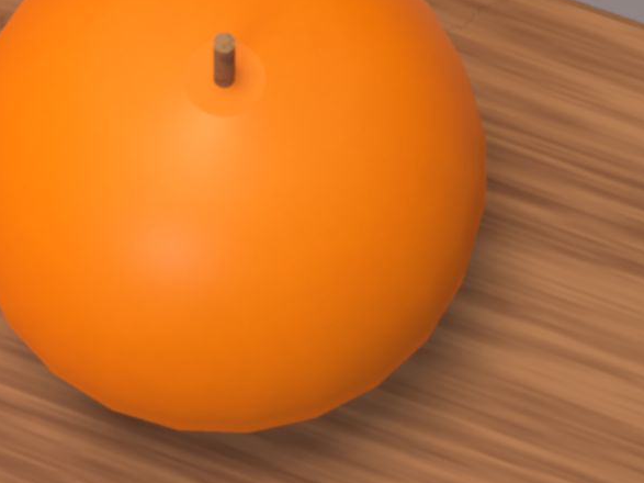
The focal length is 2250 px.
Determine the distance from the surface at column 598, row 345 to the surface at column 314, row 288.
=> approx 68 millimeters
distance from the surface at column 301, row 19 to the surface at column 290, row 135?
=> approx 15 millimeters
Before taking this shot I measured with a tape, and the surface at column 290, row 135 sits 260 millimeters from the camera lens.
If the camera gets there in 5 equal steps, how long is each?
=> That comes to 52 millimeters.
